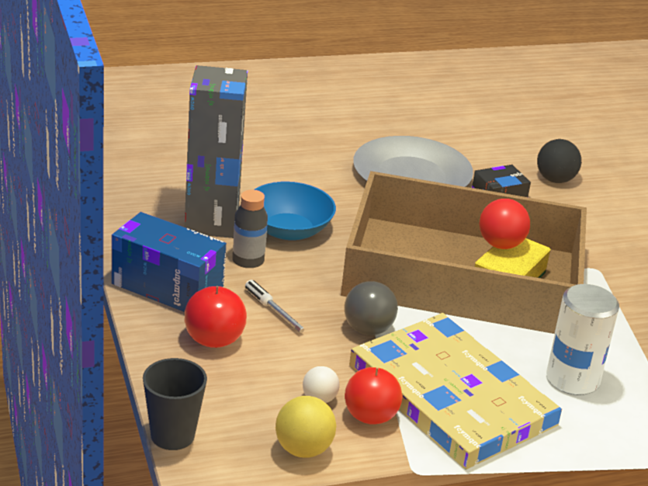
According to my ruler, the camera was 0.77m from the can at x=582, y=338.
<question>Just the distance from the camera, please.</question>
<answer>0.77m</answer>
